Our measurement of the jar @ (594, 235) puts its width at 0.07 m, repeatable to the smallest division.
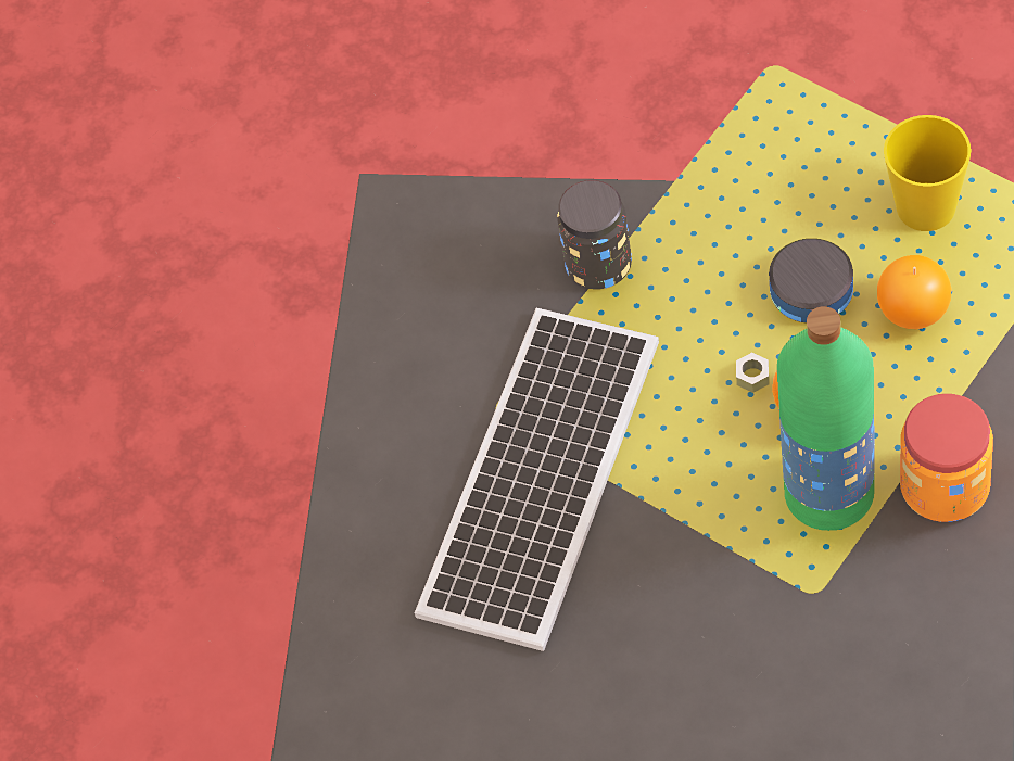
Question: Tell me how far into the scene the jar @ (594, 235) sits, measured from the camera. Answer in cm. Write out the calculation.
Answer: Real size ≈ 7.0 cm (given)
Opposite edges: (561, 240), (627, 229)
Apparent size = √((627 − 561)² + (240 − 229)²) = 67 px
Focal length ≈ 2970 px
Depth = focal length × real size ÷ apparent size = 2970 × 7.0 ÷ 67 = 310.3 cm
